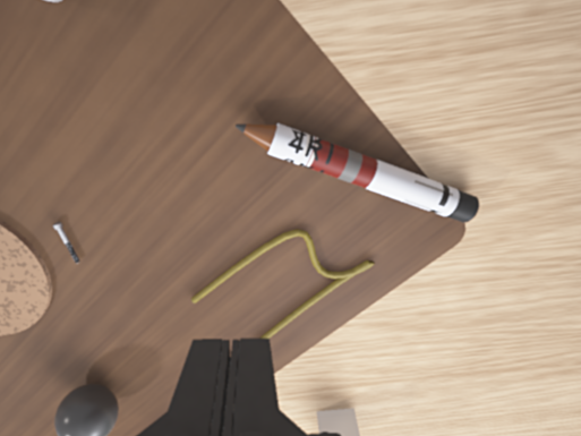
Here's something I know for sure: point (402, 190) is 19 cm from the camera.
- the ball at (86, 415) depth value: 23 cm
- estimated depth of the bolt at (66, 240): 21 cm
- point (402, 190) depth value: 19 cm
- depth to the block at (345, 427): 27 cm
